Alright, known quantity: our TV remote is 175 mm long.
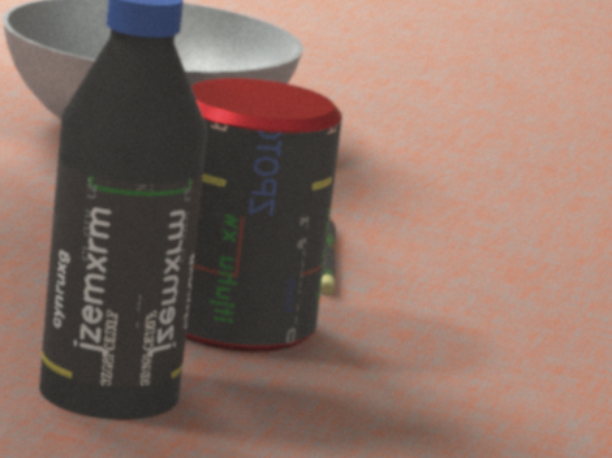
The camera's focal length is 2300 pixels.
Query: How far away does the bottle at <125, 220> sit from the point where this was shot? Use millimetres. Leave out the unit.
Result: 920
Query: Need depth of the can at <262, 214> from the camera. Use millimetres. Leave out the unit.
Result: 1012
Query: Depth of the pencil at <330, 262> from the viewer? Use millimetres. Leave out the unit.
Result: 1148
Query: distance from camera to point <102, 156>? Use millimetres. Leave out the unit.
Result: 913
